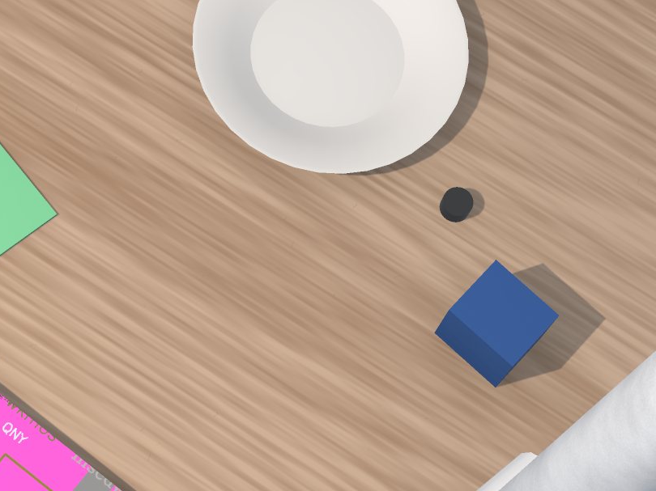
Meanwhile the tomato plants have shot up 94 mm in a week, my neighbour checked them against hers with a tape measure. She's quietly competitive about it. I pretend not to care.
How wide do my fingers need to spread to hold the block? 49 mm
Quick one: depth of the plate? 1255 mm
